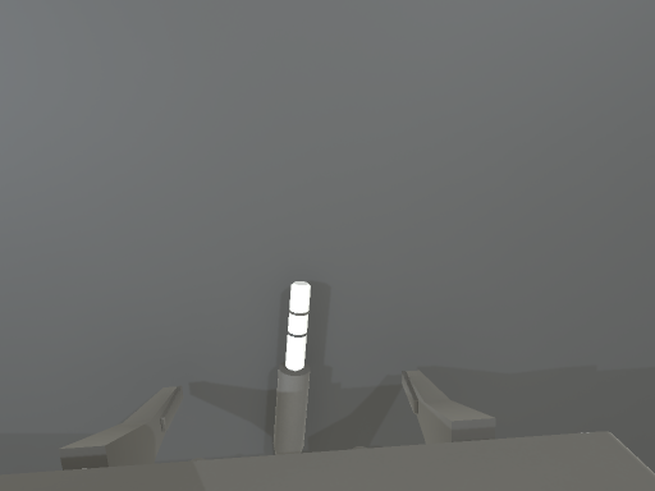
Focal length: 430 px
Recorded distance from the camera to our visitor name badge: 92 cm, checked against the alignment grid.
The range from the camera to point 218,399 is 15.4 cm.
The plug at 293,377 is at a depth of 14.1 cm.
